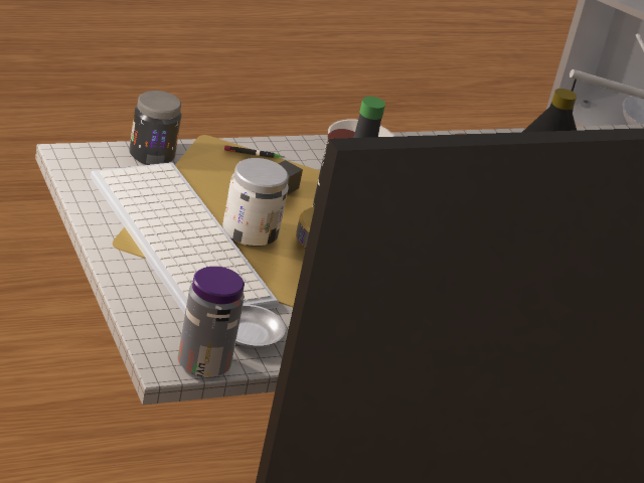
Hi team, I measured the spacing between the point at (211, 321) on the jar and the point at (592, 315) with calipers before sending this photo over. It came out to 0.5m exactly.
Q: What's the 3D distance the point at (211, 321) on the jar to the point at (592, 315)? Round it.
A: 0.5m.
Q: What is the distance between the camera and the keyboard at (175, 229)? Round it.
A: 2.2m.
